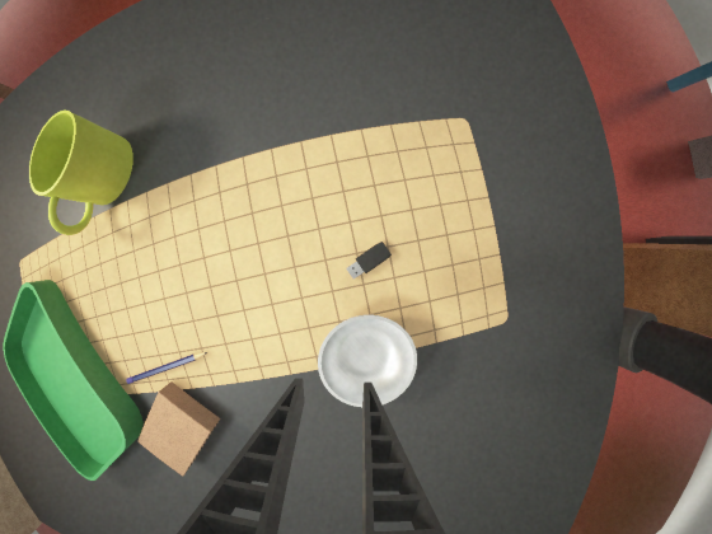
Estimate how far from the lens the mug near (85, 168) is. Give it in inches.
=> 7.6 in.
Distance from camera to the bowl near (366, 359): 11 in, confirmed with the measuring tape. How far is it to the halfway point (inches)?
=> 5.5 in.
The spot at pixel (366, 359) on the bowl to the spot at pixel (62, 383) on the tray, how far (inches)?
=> 17.5 in.
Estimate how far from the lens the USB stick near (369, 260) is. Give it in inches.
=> 10.7 in.
